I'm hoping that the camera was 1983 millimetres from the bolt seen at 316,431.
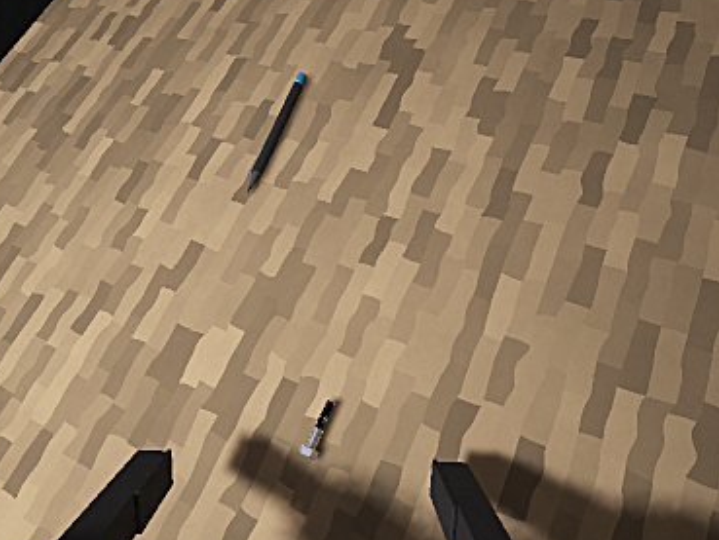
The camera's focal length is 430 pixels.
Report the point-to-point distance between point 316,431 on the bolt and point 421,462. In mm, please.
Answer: 49 millimetres
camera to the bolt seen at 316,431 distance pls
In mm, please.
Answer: 190 millimetres
